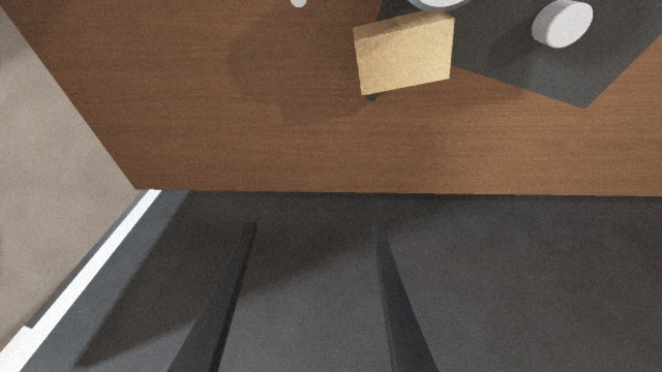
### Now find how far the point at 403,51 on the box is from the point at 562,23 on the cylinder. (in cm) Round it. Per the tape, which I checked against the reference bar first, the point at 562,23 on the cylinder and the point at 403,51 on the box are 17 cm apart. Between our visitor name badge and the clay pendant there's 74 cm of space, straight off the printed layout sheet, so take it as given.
17 cm

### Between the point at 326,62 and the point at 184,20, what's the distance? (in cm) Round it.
17 cm

